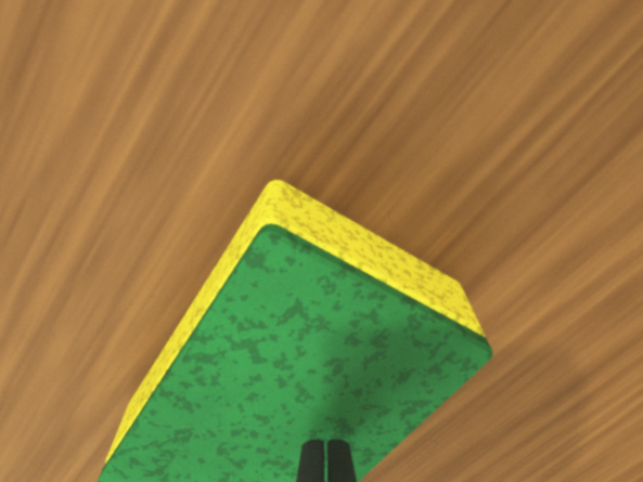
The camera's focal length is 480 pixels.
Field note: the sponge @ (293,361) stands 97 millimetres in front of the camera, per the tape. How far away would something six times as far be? It works out to 582 millimetres.
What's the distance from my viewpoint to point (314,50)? Measured from the camera, point (314,50) is 92 millimetres away.
